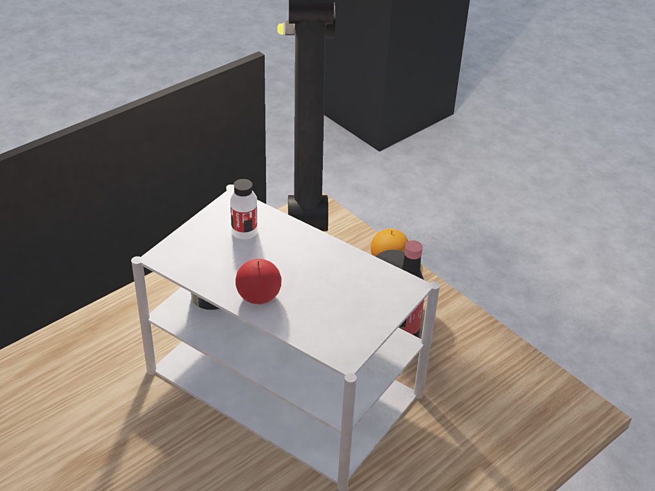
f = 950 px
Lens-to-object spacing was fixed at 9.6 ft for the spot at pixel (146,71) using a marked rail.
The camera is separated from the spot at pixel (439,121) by 9.1 ft.
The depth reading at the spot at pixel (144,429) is 4.3 ft.
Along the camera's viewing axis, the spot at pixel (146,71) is 9.6 ft out.
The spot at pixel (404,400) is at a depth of 4.4 ft.
